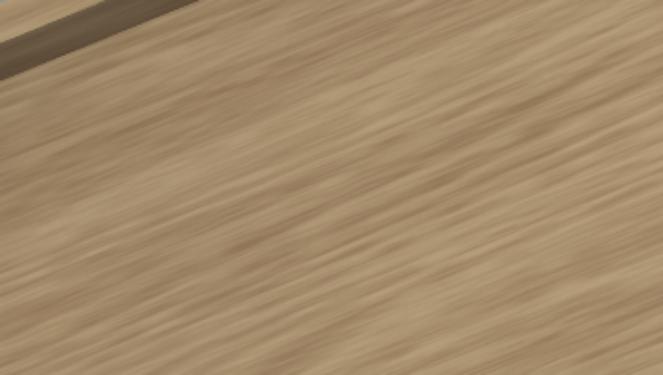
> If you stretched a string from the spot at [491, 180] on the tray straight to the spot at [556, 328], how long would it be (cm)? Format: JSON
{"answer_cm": 2.7}
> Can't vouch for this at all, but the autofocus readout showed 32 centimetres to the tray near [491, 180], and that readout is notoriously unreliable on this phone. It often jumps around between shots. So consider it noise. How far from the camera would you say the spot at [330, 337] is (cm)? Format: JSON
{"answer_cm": 17.9}
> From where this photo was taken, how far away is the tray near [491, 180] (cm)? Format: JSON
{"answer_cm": 17.9}
